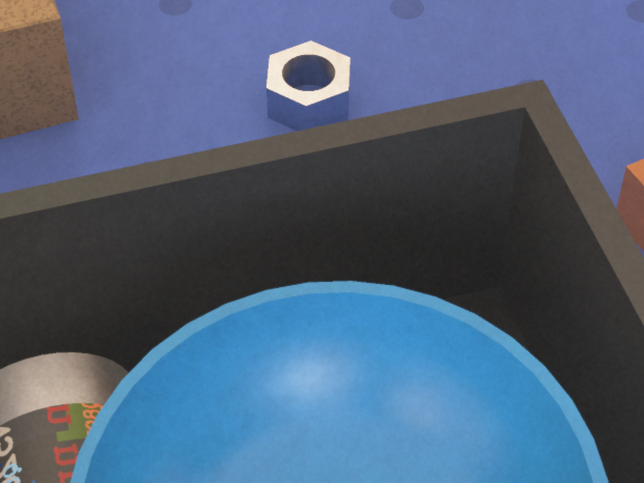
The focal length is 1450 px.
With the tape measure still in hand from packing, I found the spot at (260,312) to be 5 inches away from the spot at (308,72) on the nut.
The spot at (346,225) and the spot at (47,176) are 3.7 inches apart.
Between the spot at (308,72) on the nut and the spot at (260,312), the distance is 5 inches.
